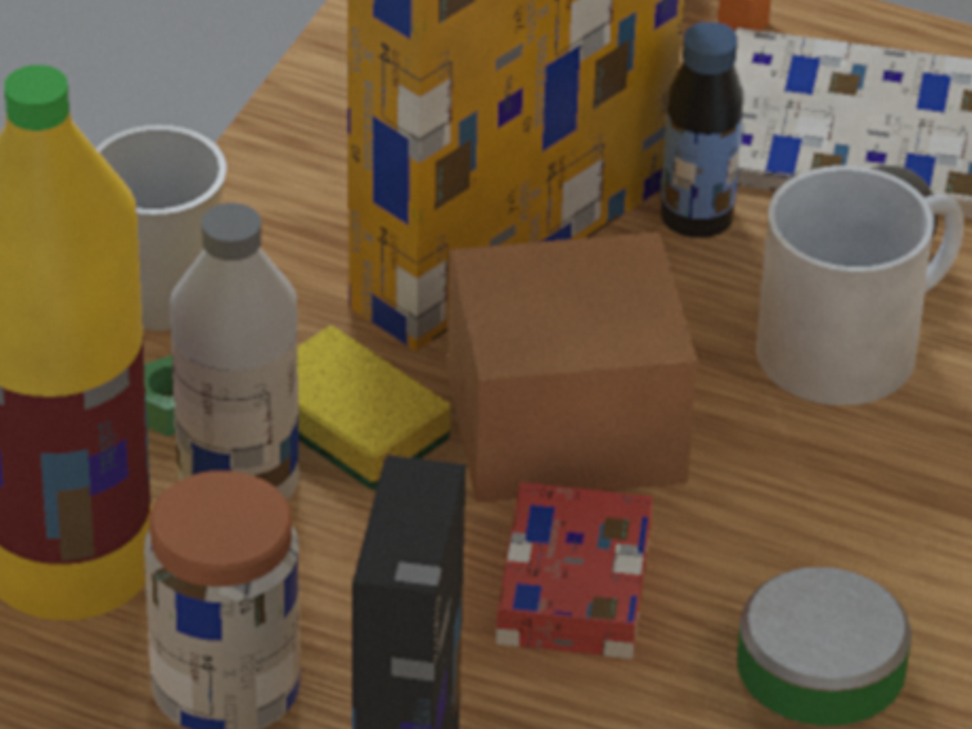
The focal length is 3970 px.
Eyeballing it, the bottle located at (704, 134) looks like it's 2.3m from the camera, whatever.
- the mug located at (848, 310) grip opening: 0.1m.
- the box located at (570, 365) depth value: 2m.
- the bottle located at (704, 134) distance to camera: 2.2m.
